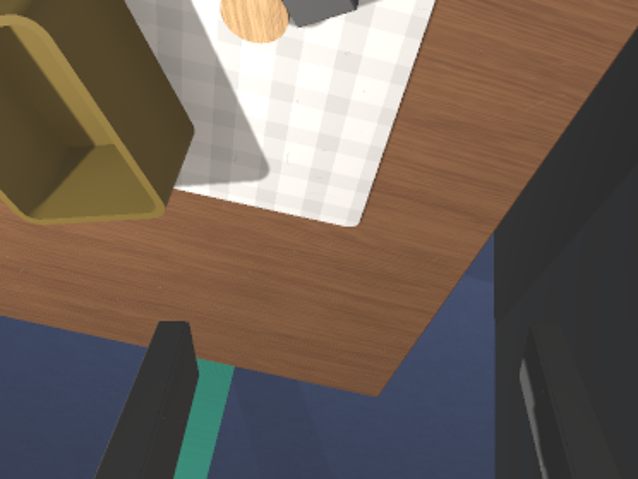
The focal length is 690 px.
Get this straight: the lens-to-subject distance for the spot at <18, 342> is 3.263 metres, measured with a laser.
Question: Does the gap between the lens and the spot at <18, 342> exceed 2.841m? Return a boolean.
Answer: True

